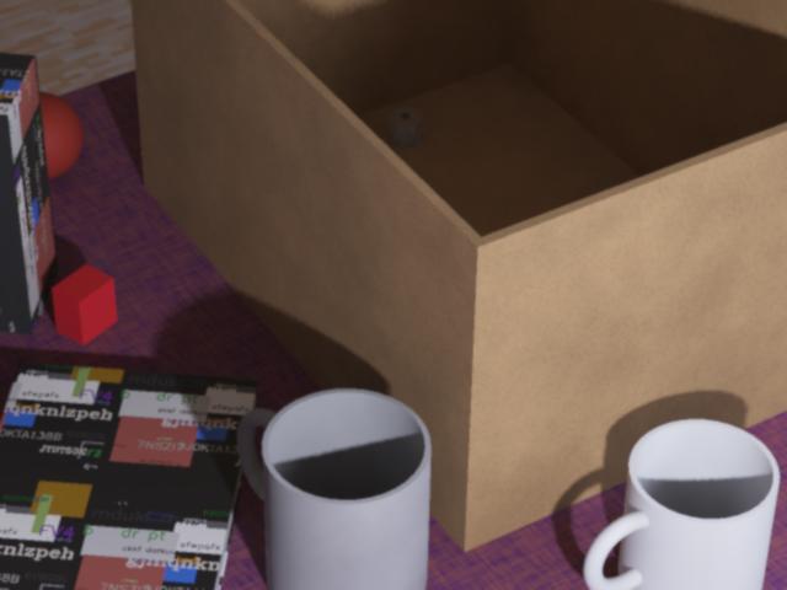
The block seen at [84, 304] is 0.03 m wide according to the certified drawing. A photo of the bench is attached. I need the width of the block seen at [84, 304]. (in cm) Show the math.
Actual span = 3.0 cm (your figure)
Answer: 3.0 cm
